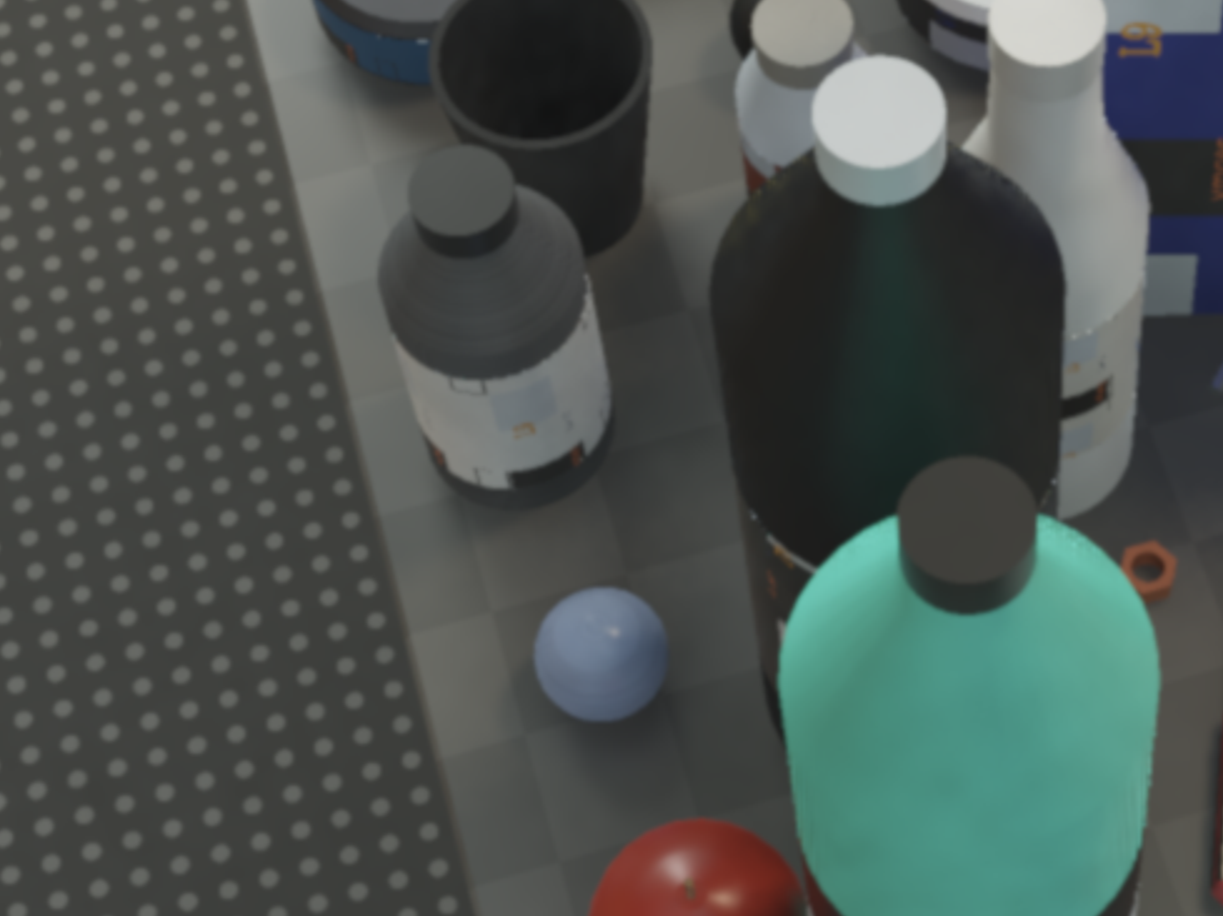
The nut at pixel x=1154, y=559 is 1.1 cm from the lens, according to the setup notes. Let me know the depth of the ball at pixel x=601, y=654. Roughly 1.008 m
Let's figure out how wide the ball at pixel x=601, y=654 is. Roughly 0.038 m
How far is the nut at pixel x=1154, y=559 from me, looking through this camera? It looks closer to 1.063 m, so I'd double-check that 1.1 cm.
